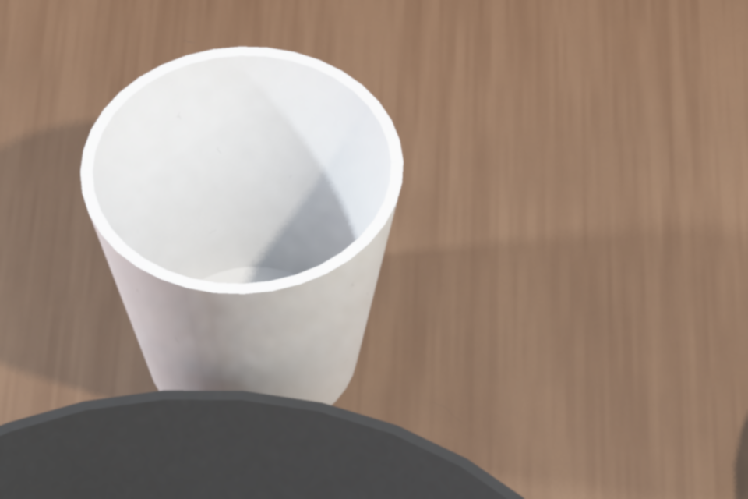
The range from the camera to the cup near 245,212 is 91 centimeters.
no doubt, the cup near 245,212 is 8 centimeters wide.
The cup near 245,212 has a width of 8 centimeters.
